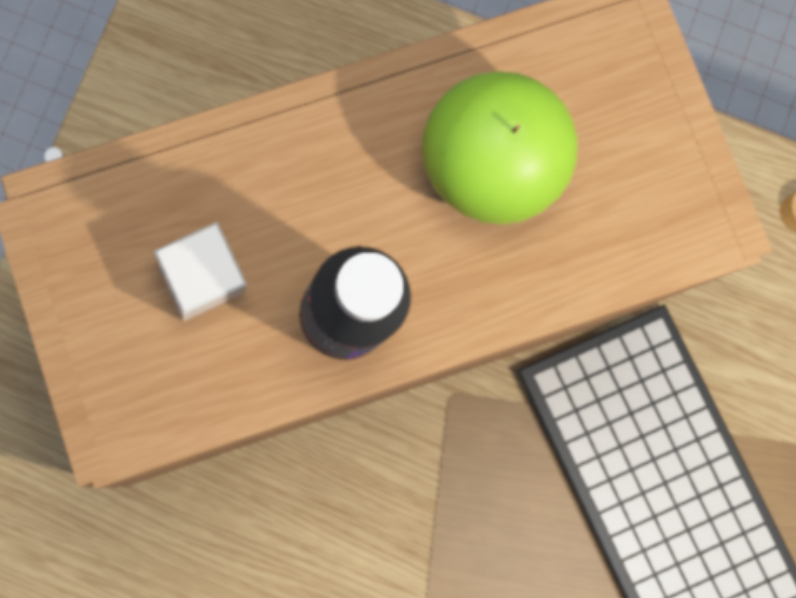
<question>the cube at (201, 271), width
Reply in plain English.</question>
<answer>0.038 m or so.</answer>
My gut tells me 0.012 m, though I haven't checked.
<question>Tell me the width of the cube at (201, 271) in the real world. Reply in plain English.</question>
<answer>I'd estimate 0.038 m.</answer>
